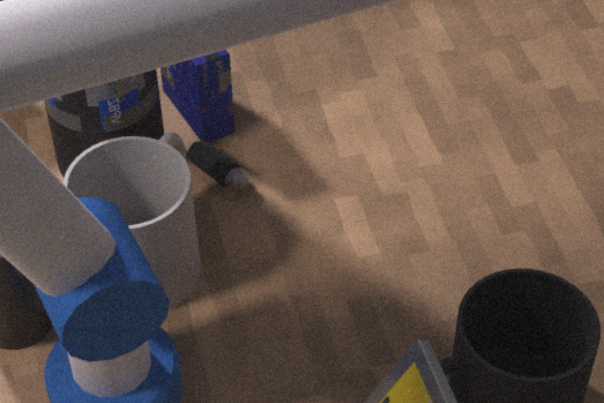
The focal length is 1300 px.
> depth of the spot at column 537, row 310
0.87 m
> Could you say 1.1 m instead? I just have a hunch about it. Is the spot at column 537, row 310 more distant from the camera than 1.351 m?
No
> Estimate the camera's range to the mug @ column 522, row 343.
0.9 m
